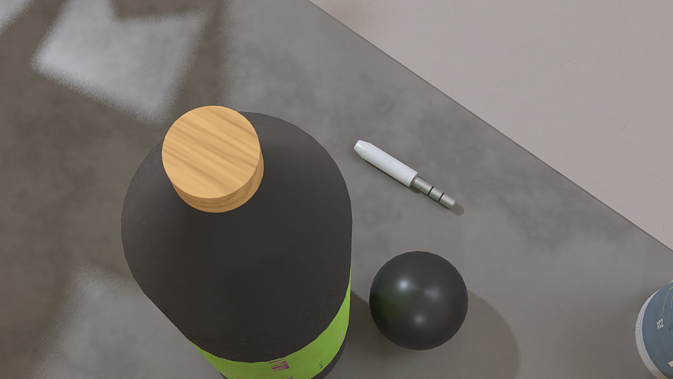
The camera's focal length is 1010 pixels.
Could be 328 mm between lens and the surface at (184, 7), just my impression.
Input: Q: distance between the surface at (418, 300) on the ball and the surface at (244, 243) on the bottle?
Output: approximately 232 mm
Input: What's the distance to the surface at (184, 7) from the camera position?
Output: approximately 670 mm
